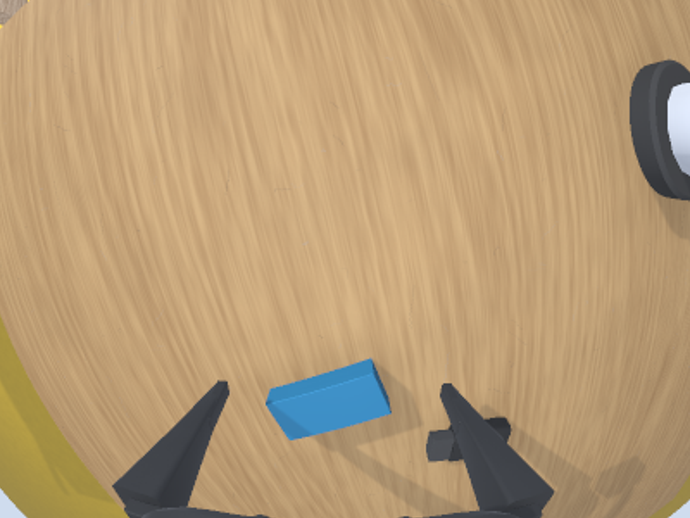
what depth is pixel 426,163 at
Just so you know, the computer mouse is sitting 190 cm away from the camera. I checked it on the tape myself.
14 cm
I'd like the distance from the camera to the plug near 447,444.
16.7 cm
